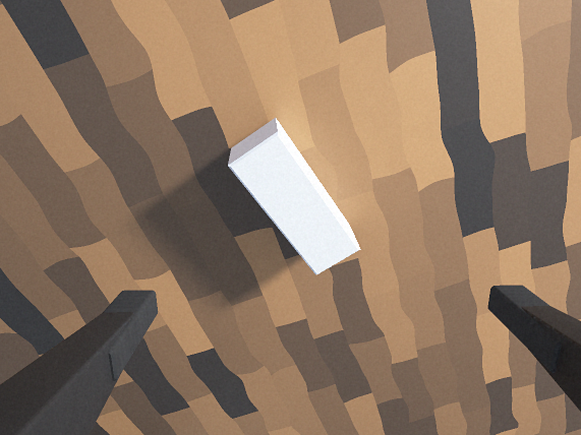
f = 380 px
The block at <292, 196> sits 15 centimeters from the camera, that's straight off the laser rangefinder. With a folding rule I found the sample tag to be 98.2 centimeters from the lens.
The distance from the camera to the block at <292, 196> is 15 centimeters.
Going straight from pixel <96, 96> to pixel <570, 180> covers 21.9 centimeters.
